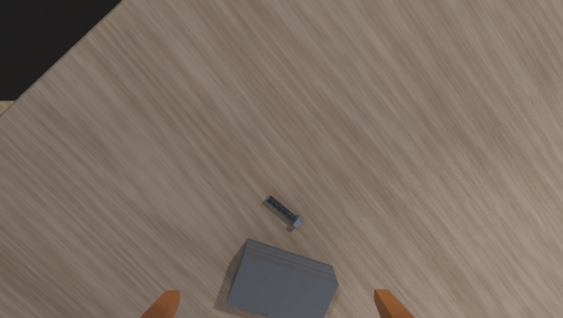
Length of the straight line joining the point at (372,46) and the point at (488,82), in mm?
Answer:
73 millimeters
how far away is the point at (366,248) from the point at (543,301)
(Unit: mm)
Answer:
132 millimeters
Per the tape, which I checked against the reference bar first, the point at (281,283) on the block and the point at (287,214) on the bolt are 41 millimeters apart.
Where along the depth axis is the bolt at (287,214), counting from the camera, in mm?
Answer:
186 millimeters
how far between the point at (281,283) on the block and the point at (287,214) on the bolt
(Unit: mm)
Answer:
41 millimeters
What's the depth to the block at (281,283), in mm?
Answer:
179 millimeters
